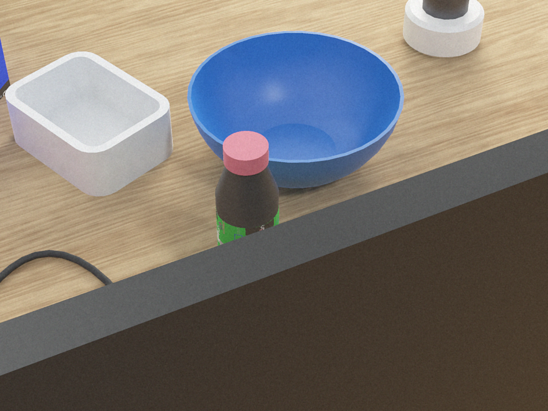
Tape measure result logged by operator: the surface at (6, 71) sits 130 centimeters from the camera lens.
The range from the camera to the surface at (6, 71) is 130 centimeters.
